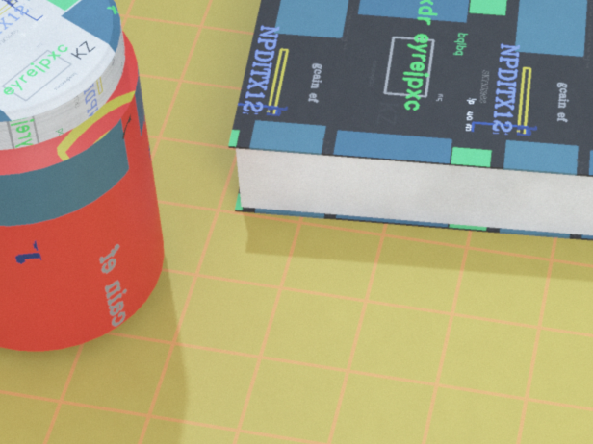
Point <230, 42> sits 69.1 cm from the camera.
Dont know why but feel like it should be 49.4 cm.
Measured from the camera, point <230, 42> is 69.1 cm away.
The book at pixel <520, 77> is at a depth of 62.9 cm.
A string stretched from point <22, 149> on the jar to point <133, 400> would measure 9.8 cm.
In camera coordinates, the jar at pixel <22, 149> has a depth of 53.4 cm.
